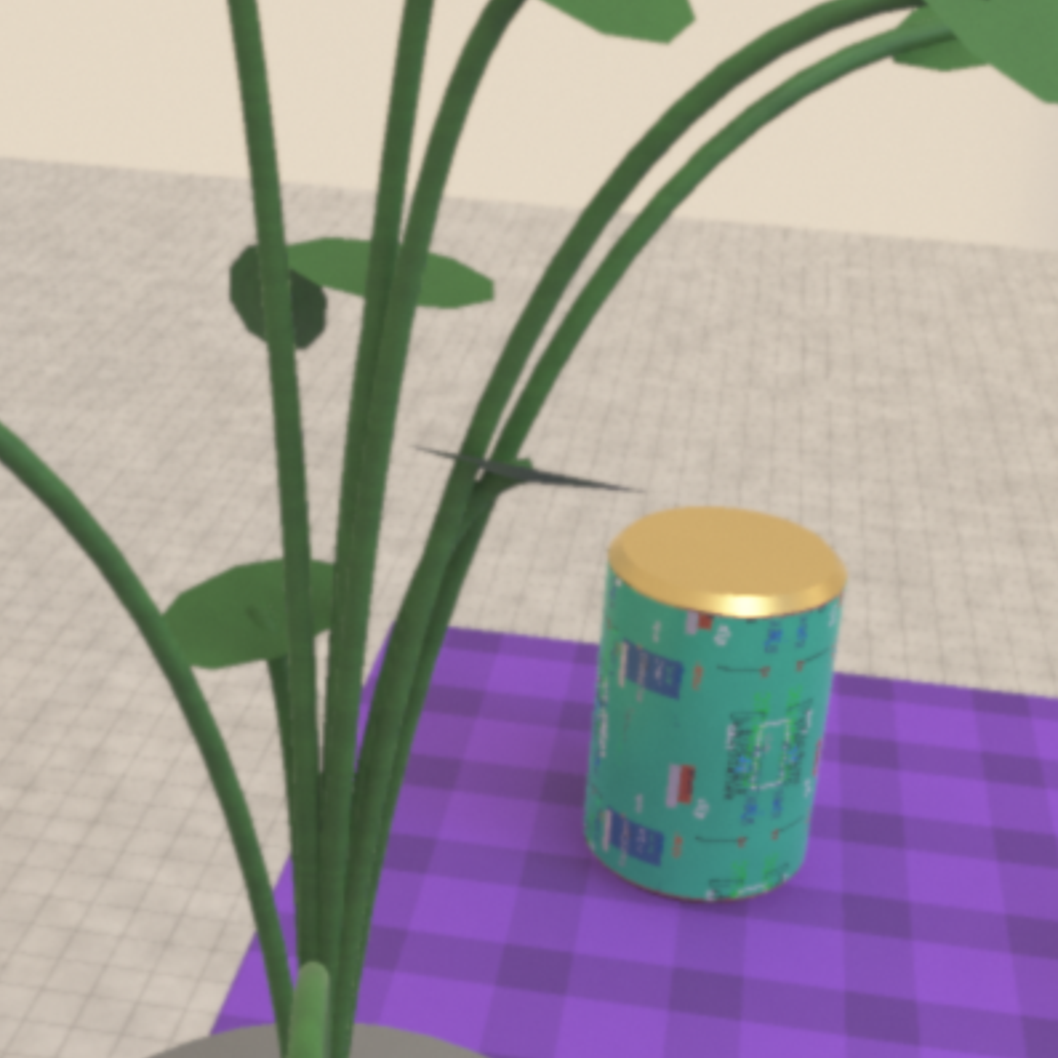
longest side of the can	12.5 centimetres.
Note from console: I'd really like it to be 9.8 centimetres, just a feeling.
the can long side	12.5 centimetres.
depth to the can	56.8 centimetres.
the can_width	7.1 centimetres.
